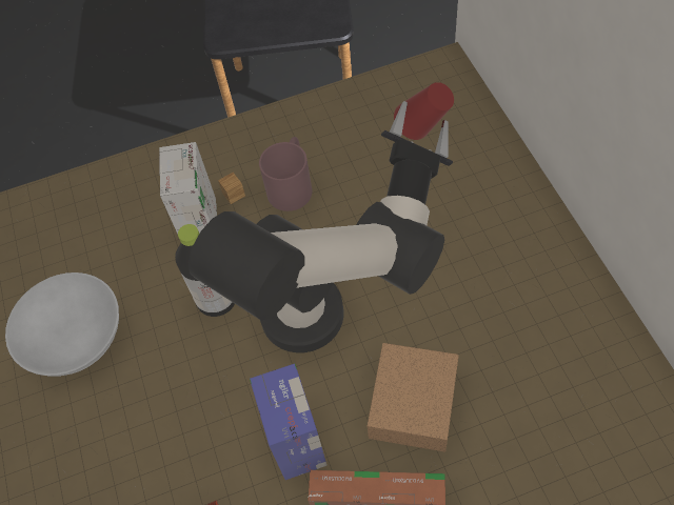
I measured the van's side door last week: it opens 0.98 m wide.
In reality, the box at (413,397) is 0.11 m wide.
